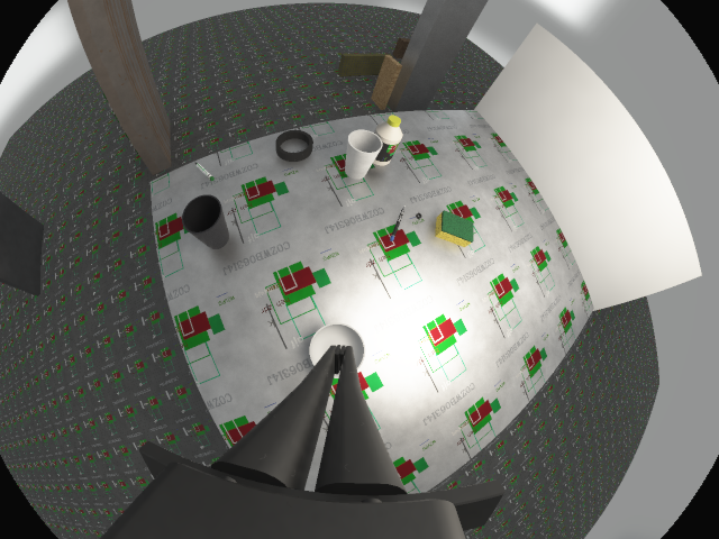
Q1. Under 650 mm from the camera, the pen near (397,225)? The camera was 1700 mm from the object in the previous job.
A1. yes

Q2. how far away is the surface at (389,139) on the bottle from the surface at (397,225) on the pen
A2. approx. 202 mm

